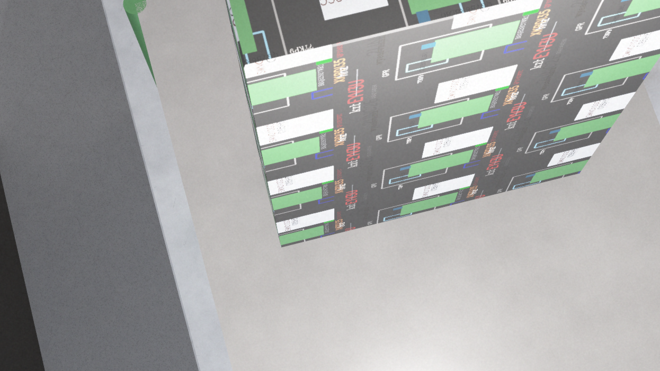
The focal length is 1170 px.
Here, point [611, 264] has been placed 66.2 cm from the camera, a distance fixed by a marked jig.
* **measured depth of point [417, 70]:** 44.8 cm.
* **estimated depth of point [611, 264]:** 66.2 cm.
